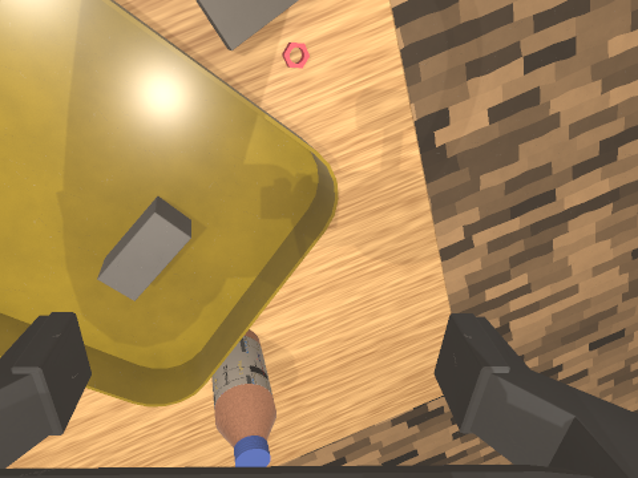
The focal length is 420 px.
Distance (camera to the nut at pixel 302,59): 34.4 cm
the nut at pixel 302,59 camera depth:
34.4 cm
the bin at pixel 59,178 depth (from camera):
33 cm
